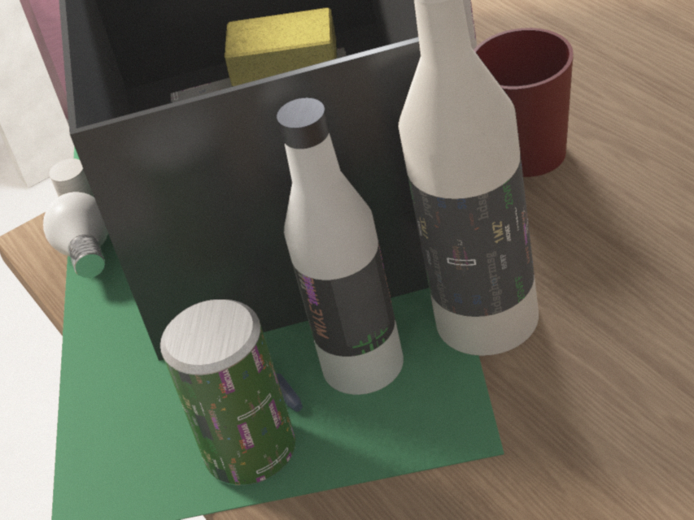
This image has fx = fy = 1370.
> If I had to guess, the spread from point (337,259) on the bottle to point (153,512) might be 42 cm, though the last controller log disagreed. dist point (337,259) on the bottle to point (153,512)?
Approx. 21.8 cm.
